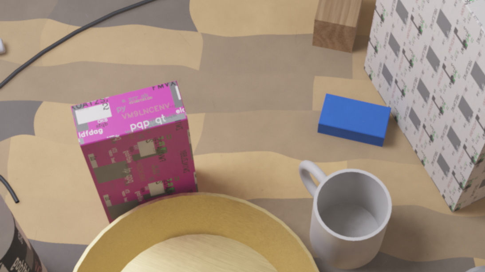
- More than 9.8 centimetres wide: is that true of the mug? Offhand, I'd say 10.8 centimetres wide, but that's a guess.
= no
